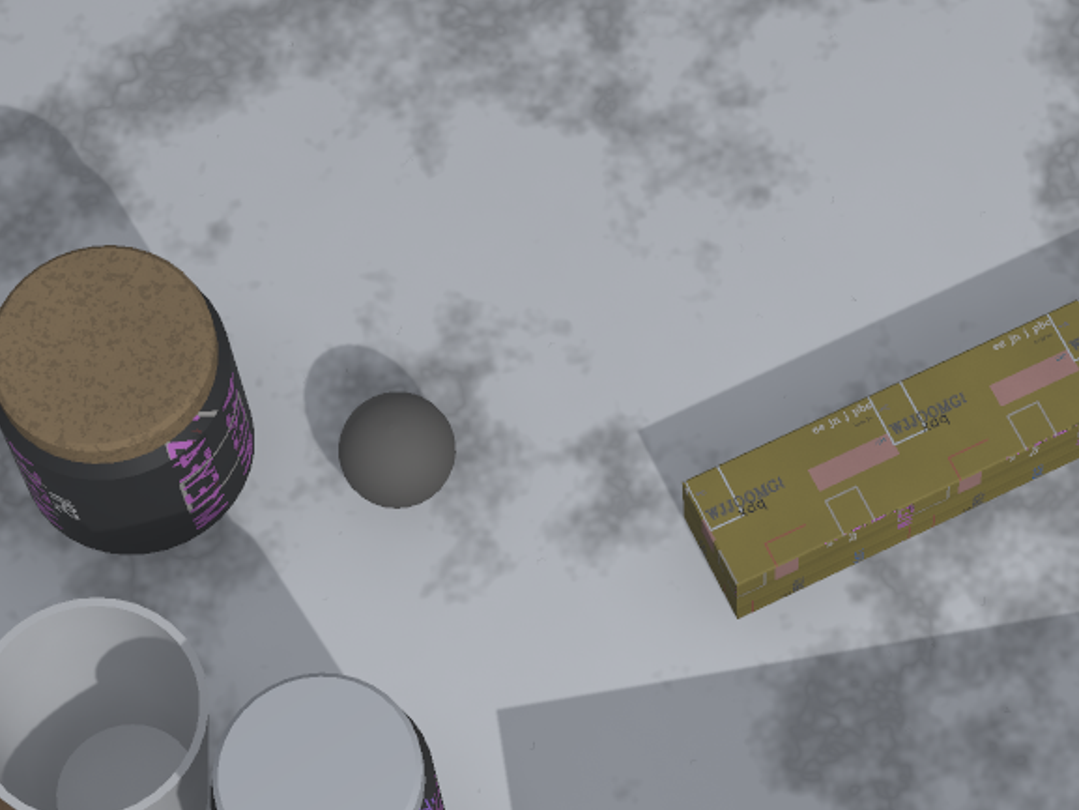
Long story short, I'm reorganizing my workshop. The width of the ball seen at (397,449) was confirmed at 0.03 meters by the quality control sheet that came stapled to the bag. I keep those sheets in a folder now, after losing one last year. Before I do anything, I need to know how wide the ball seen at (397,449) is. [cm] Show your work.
True size ≈ 3.0 cm (given)
Answer: 3.0 cm
